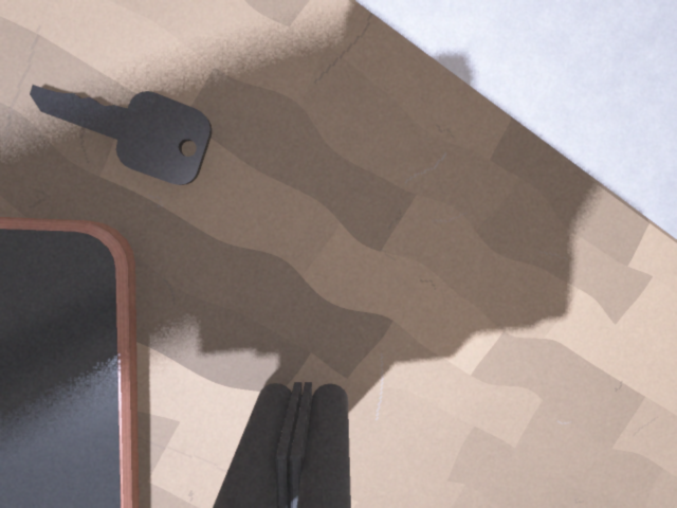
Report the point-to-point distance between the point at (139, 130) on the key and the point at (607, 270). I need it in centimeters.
13.4

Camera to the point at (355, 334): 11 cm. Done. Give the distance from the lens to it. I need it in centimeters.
11

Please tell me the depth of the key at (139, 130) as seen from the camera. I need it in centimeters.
9.1

